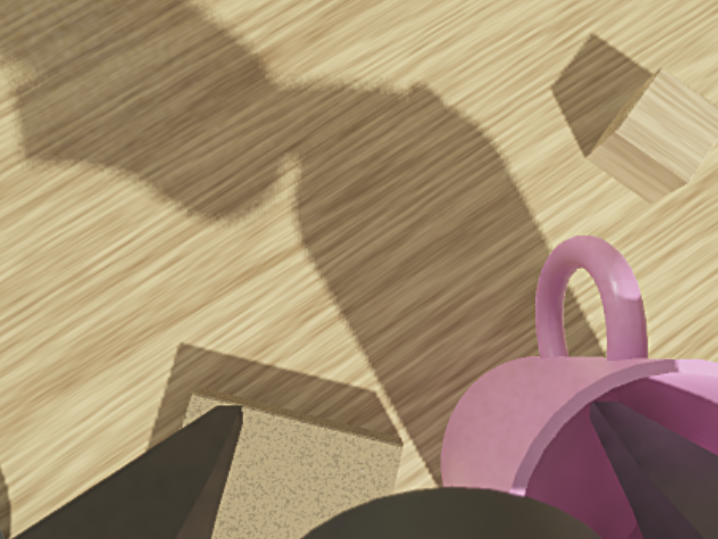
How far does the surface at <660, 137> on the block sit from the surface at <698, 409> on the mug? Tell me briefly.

Around 0.101 meters.

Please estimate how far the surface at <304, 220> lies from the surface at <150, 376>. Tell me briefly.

Just about 0.086 meters.

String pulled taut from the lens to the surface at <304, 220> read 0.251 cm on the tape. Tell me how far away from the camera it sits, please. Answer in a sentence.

About 0.251 meters, going by the photo. Is 0.251 cm a typo?

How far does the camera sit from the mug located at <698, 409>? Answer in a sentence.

The depth is 0.174 meters.

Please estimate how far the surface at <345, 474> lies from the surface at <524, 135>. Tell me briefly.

0.154 meters

